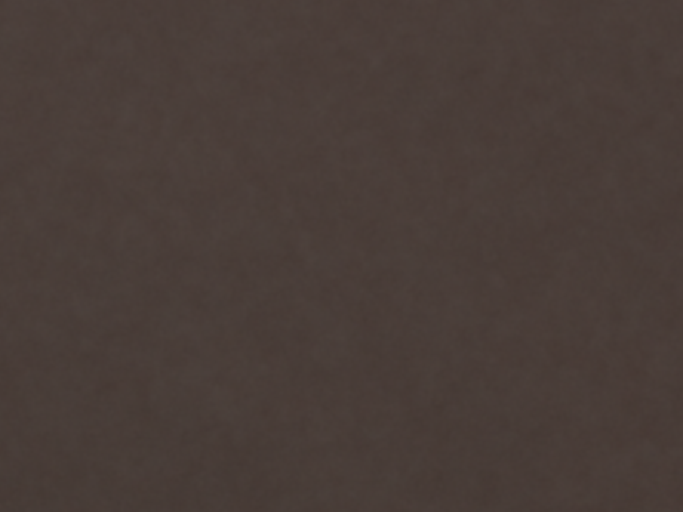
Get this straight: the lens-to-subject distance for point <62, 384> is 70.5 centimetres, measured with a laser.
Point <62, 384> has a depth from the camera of 70.5 centimetres.
